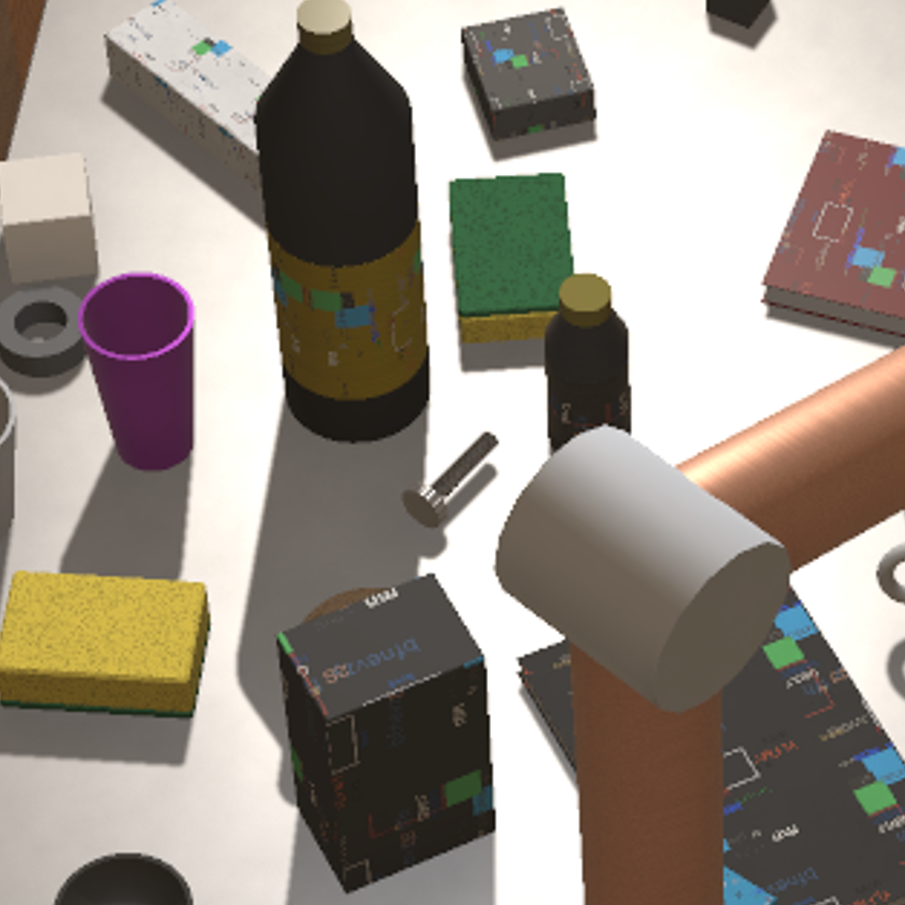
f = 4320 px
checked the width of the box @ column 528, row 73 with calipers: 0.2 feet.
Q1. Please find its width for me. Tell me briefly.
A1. 0.2 feet

